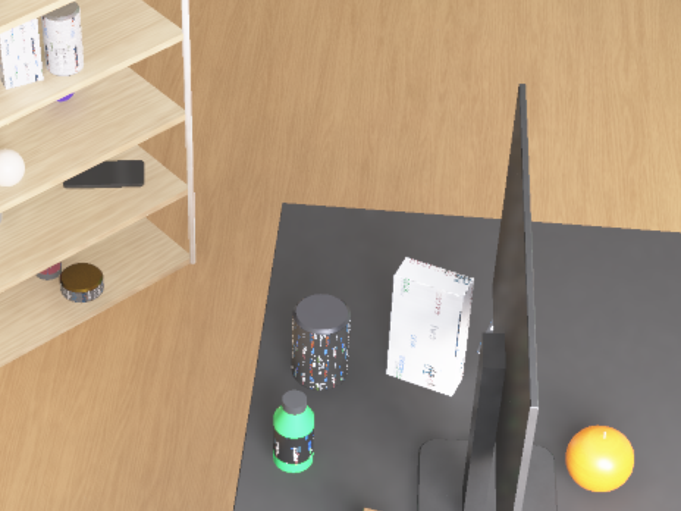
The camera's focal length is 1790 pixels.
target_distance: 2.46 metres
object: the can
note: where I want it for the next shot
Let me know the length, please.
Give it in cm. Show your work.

Distance ≈ 231.1 cm
Edge pixels: (321, 294), (321, 389)
Size in the image = 389 − 294 = 95 px
Physical size = distance × size in the image / focal length = 231.1 × 95 / 1790 = 12.3 cm
